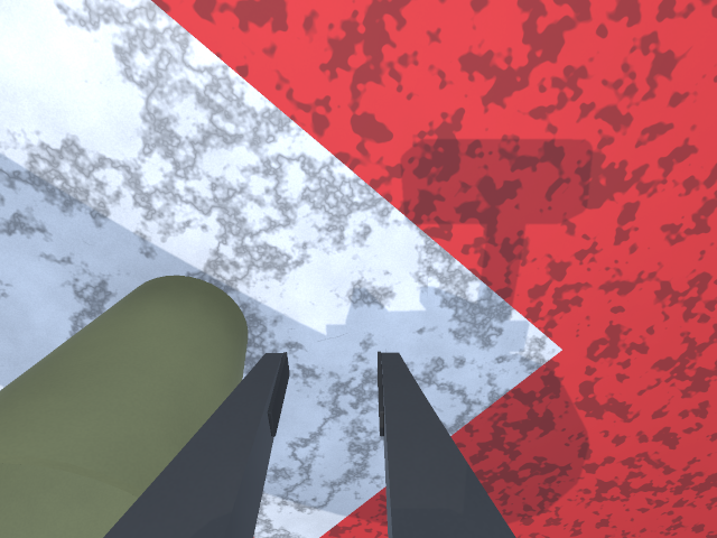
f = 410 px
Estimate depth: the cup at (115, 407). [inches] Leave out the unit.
4.6

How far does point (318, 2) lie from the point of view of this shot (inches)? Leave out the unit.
6.1

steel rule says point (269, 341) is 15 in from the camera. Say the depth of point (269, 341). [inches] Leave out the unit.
15

